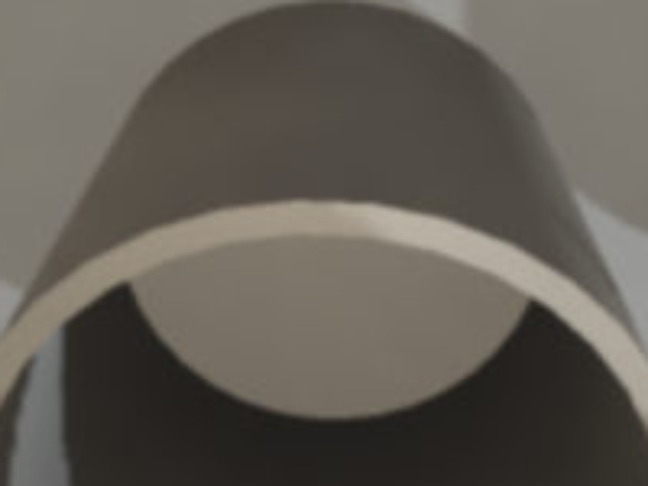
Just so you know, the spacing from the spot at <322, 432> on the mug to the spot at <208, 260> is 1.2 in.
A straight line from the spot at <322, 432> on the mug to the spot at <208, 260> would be 1.2 in long.
